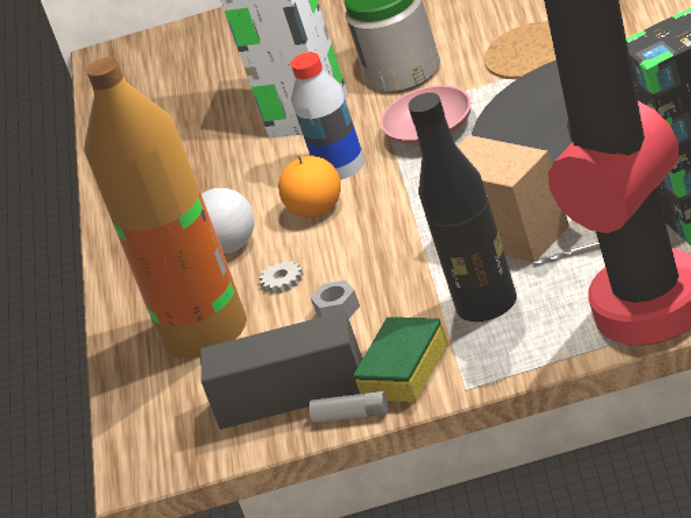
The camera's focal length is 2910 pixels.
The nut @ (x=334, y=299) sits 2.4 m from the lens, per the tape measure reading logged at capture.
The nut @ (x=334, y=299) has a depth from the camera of 2.4 m.
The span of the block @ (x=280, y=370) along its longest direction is 0.13 m.
